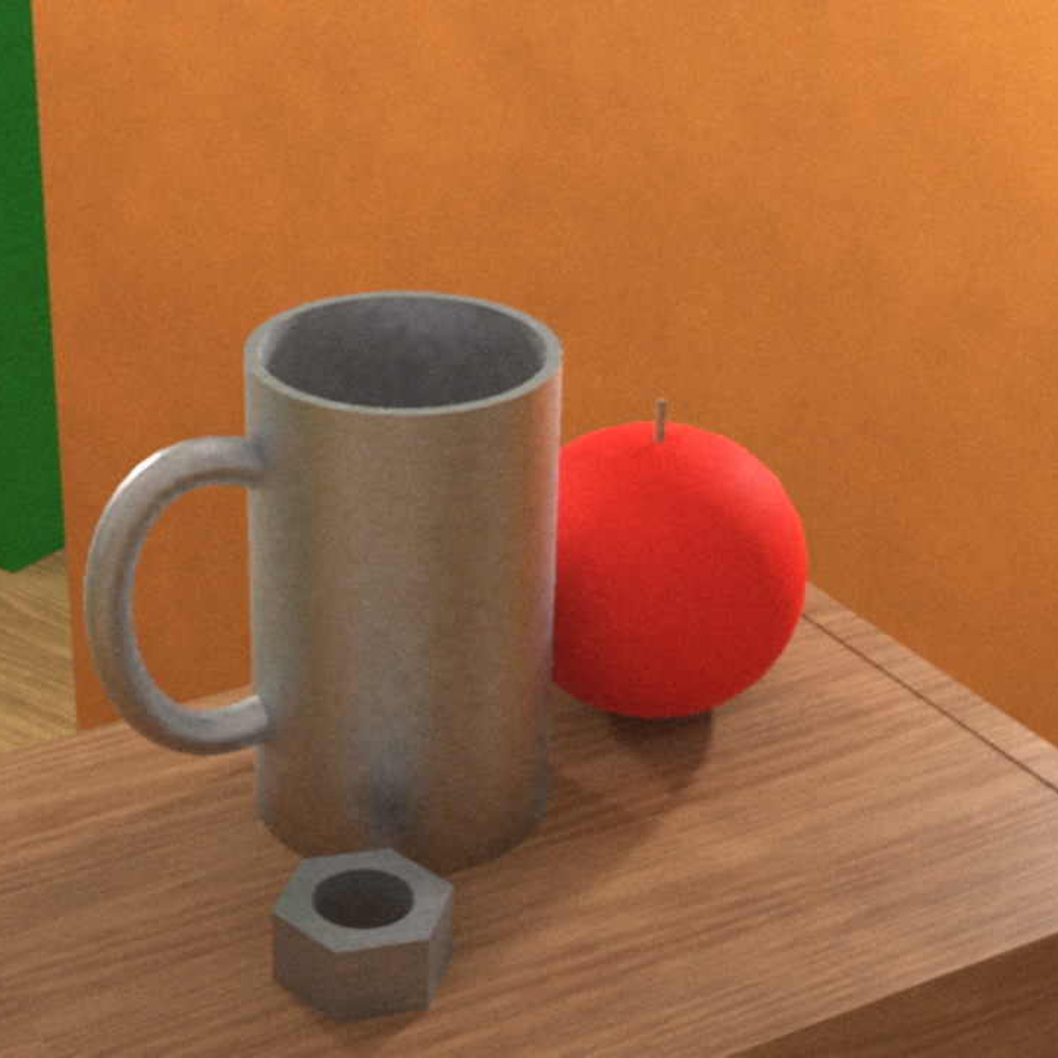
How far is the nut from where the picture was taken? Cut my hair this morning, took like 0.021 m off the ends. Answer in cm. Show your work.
Physical span: about 3.5 cm
Edge pixels: (272, 935), (451, 935)
Span in pixels = 451 - 272 = 179 px
Focal length: about 2540 px
Distance from the camera = focal length * physical span / span in pixels = 2540 * 3.5 / 179 = 49.7 cm
